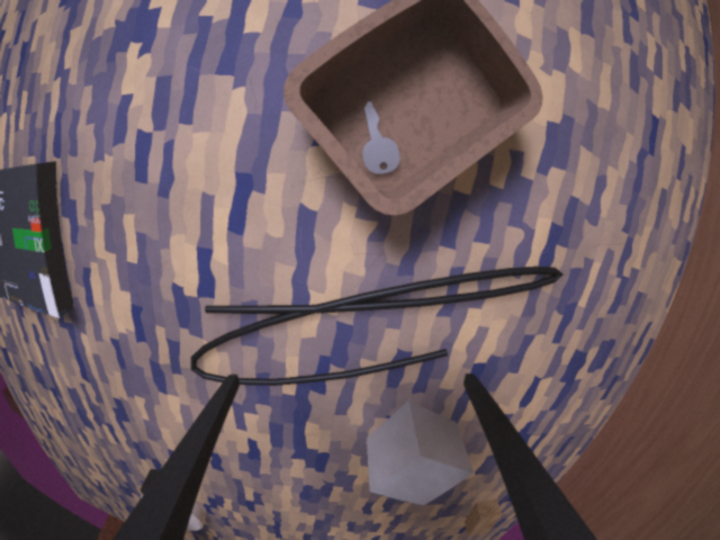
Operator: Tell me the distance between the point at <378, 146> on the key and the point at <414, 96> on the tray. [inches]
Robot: 1.3 inches.
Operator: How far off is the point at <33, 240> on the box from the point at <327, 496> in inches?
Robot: 13.6 inches.
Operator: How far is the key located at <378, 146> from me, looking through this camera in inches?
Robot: 5.8 inches.
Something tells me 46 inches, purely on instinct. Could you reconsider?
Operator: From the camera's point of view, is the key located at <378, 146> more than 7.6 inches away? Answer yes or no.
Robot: No.
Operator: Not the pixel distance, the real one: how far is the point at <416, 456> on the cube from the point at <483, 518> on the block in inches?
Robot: 8.6 inches.
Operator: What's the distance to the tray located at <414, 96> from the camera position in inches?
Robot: 5.6 inches.
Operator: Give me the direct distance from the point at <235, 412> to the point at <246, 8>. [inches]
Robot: 10.7 inches.
